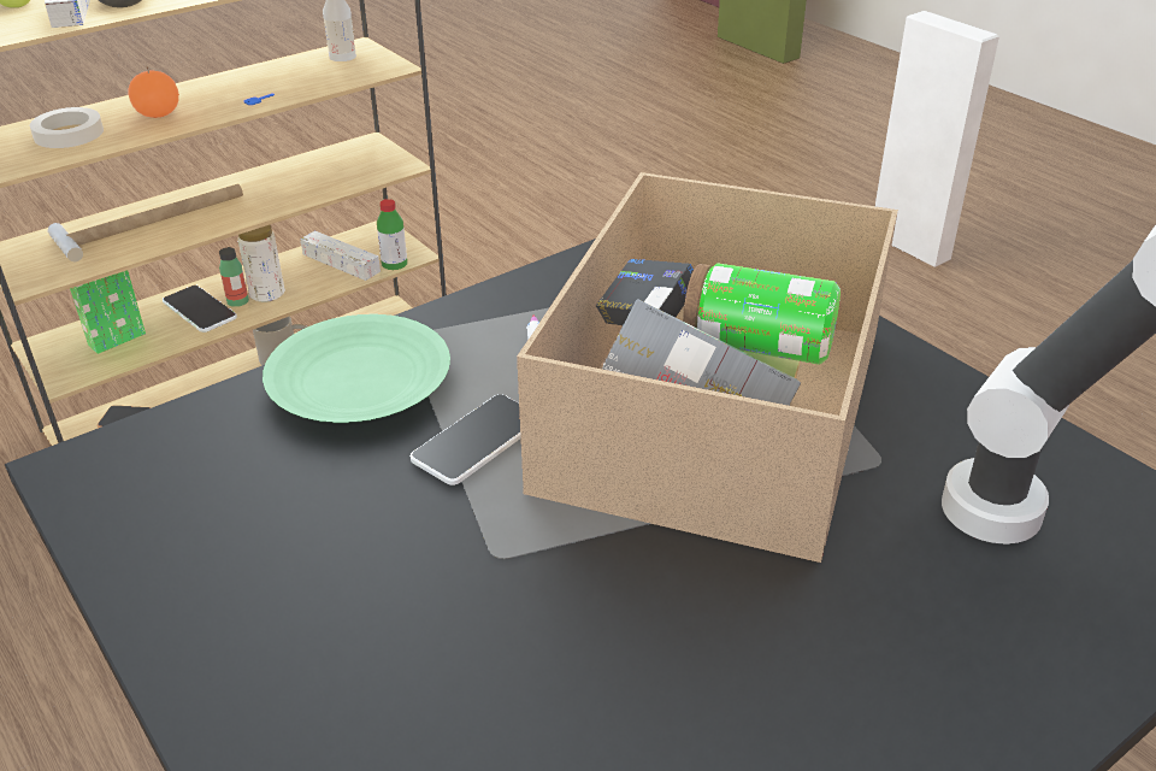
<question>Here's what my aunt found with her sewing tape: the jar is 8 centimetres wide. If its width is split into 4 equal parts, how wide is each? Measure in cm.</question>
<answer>2 centimetres</answer>
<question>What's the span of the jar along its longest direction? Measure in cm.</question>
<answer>14.6 centimetres</answer>
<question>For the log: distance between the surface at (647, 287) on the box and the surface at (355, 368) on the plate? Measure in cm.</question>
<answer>37 centimetres</answer>
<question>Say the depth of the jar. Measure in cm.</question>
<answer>109.5 centimetres</answer>
